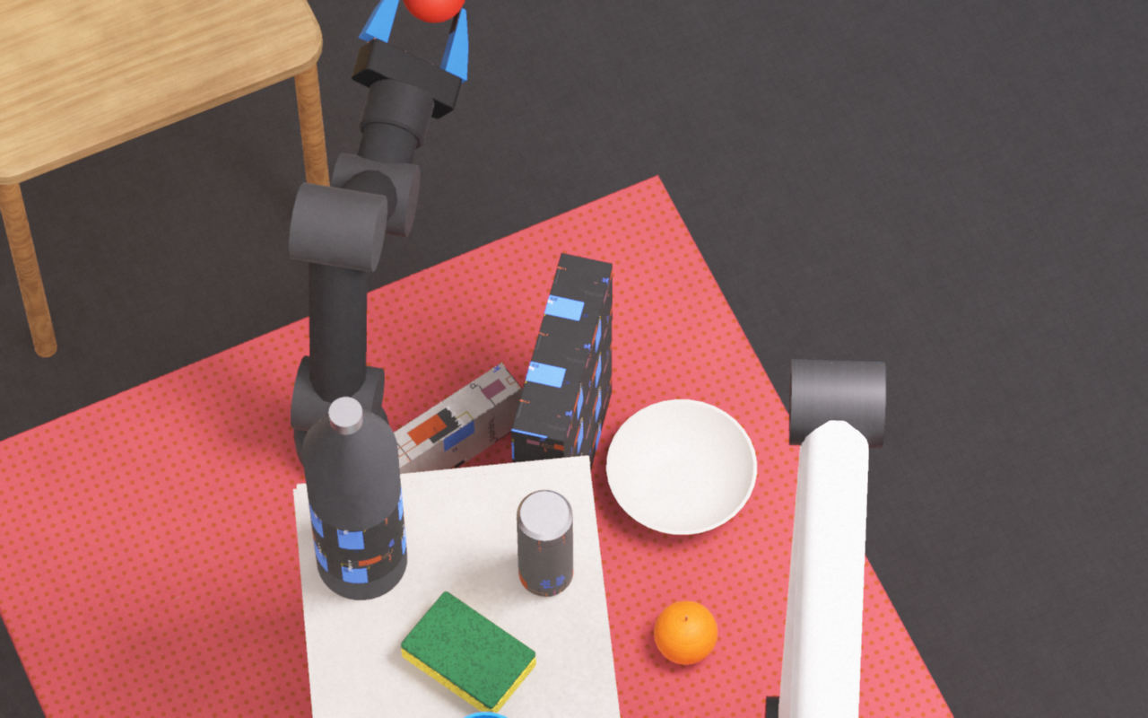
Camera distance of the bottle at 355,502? about 3.98 m
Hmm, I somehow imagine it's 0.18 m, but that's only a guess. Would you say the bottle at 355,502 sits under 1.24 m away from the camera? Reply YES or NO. NO
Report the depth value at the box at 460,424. about 4.49 m
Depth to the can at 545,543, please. about 4.06 m
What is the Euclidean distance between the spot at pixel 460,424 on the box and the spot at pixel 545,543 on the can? about 0.45 m
